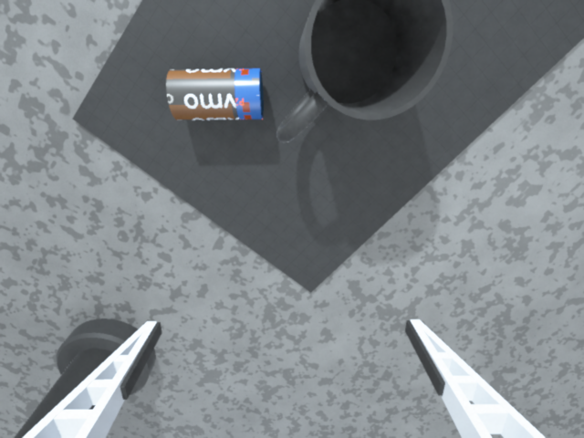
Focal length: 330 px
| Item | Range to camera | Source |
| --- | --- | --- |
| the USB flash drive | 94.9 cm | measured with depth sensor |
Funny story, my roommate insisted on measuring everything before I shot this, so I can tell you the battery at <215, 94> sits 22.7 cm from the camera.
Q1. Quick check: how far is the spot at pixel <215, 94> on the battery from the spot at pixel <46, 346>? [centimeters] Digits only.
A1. 34.5

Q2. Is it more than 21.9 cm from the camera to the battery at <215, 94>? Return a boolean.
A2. true

